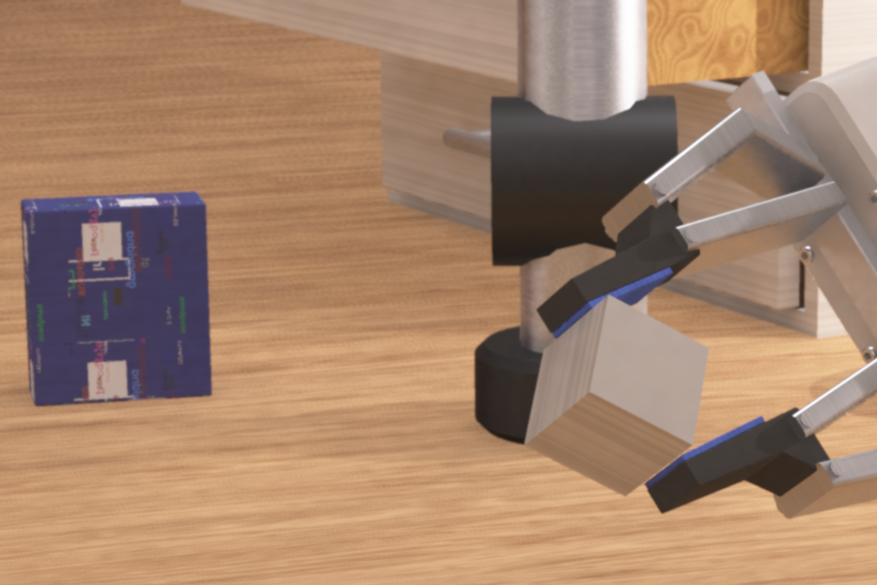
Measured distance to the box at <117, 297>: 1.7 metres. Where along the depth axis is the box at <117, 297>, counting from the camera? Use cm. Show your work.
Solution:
Depth ≈ 170.0 cm (as stated)
Answer: 170.0 cm
